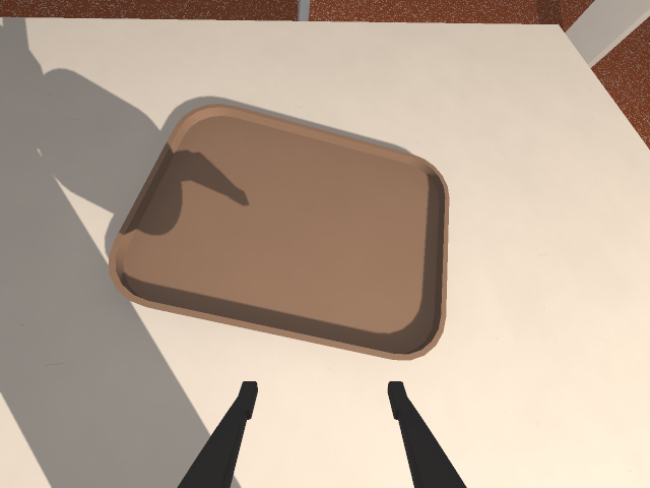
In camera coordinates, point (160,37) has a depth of 31 centimetres.
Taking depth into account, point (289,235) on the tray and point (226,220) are 6 centimetres apart.
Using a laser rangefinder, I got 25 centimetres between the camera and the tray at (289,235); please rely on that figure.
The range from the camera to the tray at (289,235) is 25 centimetres.
